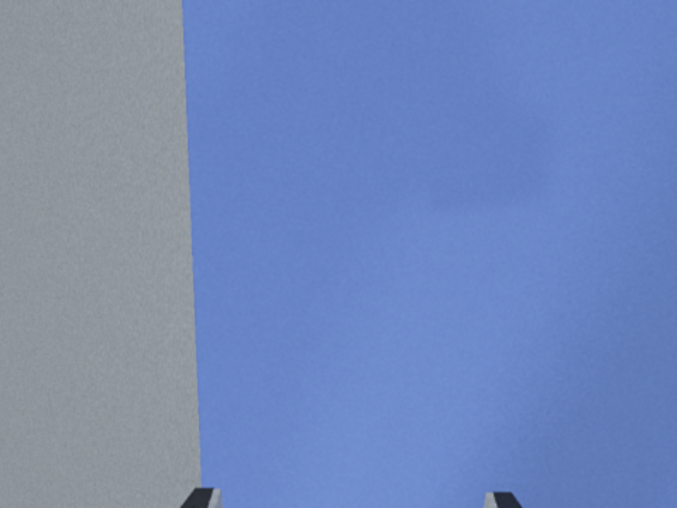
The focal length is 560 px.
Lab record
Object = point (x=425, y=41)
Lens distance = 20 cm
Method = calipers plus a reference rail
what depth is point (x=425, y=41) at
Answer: 20 cm
